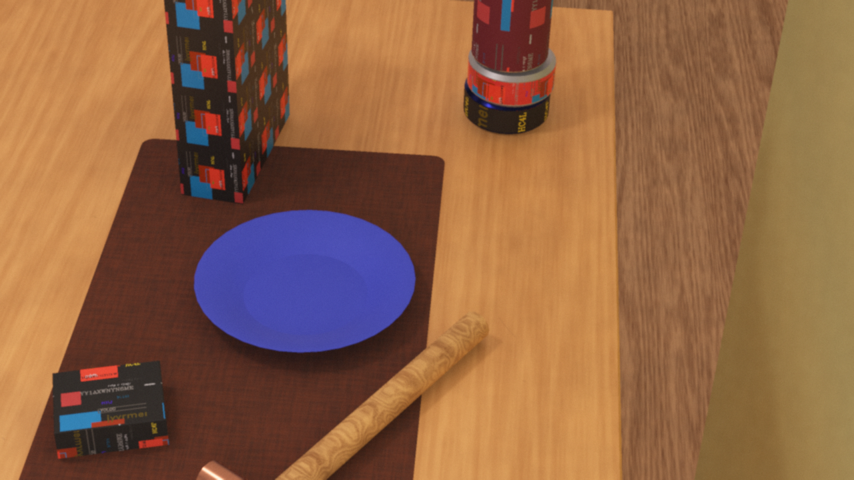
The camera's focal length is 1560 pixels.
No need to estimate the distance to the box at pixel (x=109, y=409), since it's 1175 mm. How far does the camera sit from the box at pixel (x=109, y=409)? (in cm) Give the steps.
Distance from the camera ≈ 117.5 cm (from the question)
Answer: 117.5 cm
